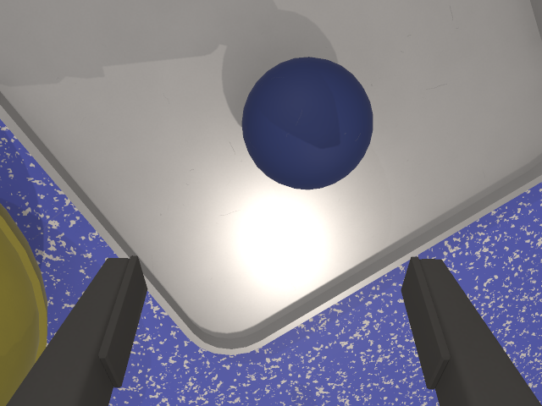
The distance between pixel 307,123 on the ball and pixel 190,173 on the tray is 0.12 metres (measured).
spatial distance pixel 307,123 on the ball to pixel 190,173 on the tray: 0.12 metres
